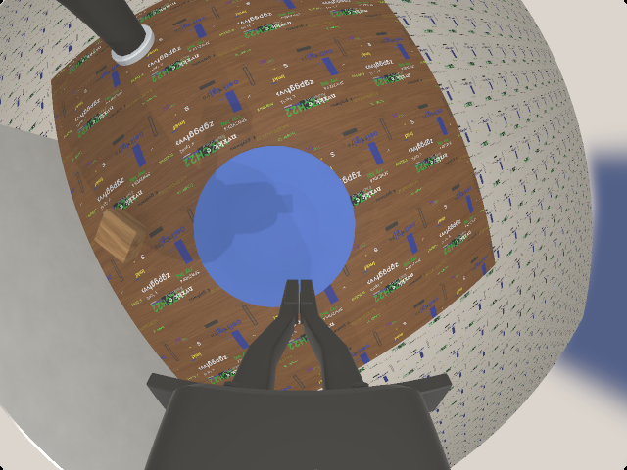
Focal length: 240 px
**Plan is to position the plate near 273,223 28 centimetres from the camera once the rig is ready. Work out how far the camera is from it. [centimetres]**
37 centimetres

